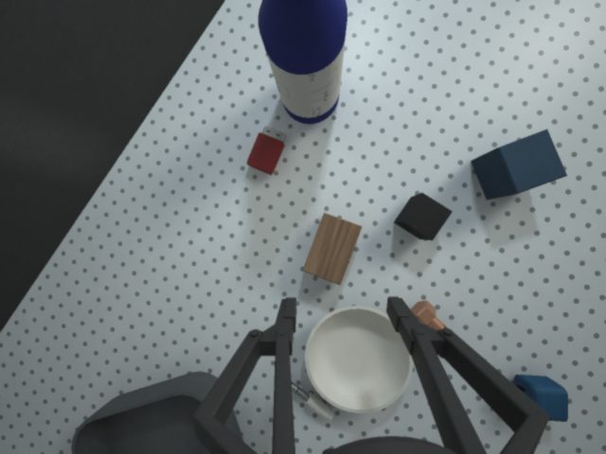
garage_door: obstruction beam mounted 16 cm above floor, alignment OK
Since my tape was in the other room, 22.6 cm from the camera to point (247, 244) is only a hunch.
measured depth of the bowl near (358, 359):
24.3 cm.
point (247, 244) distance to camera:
25.8 cm.
